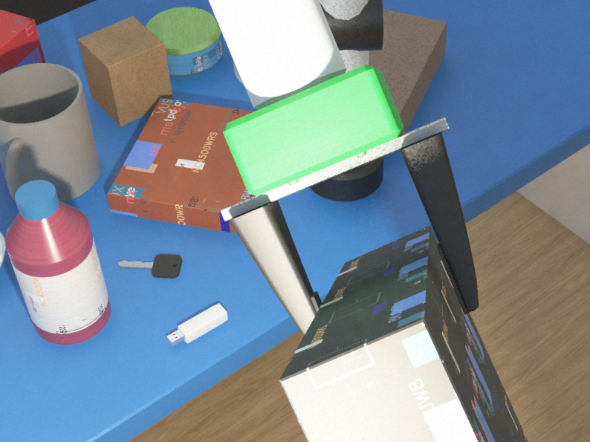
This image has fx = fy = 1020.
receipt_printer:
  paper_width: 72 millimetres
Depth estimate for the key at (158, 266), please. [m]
approx. 0.891 m
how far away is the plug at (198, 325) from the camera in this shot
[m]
approx. 0.833 m
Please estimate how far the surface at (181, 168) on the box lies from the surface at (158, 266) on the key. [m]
approx. 0.105 m
